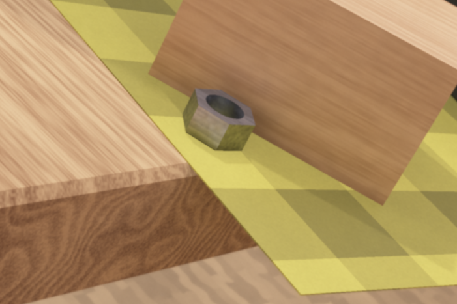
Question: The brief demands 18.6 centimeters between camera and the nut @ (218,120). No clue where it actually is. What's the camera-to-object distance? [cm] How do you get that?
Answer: Physical size ≈ 1.4 cm
Opposite edges: (188, 102), (248, 138)
Size in pixels = √((248 − 188)² + (138 − 102)²) = 70 px
Focal length ≈ 1240 px
Depth = focal length × physical size / size in pixels = 1240 × 1.4 / 70 = 24.8 cm
